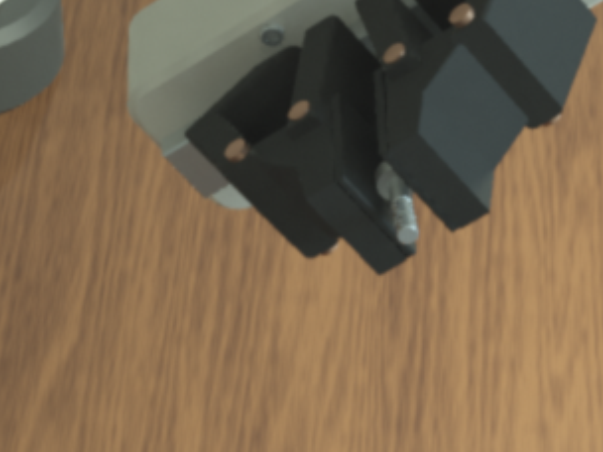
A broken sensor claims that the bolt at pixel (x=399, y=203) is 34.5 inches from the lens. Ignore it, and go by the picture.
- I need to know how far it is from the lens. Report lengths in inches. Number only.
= 26.8
